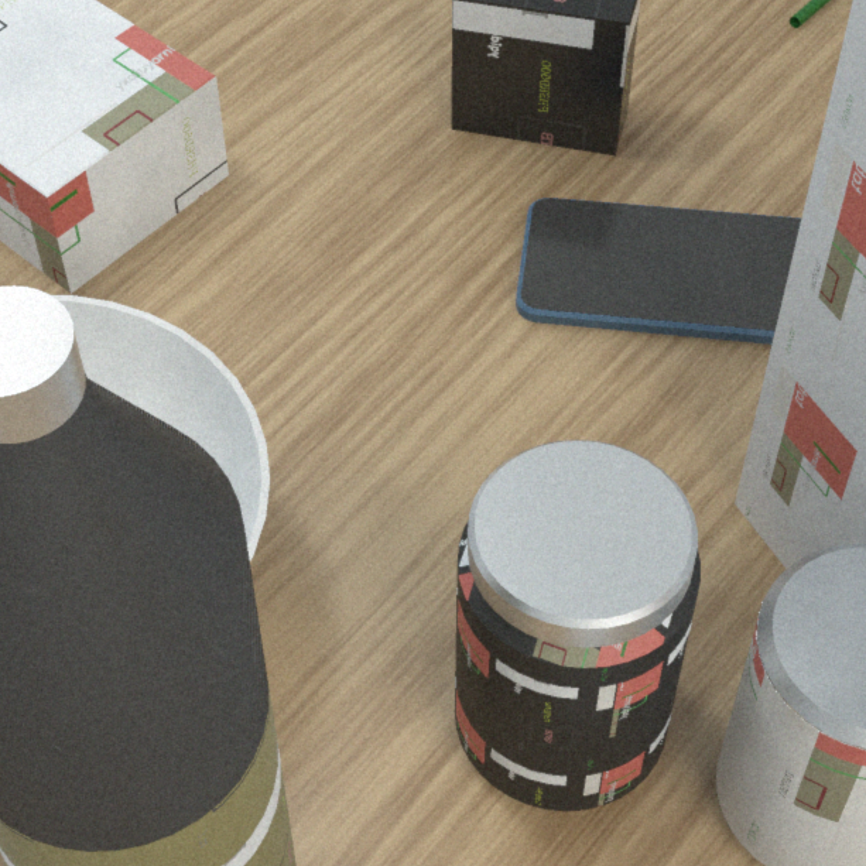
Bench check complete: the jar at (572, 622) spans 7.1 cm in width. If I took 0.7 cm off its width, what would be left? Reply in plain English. That would be 6.4 cm.
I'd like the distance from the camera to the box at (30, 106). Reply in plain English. 75.3 cm from the camera.
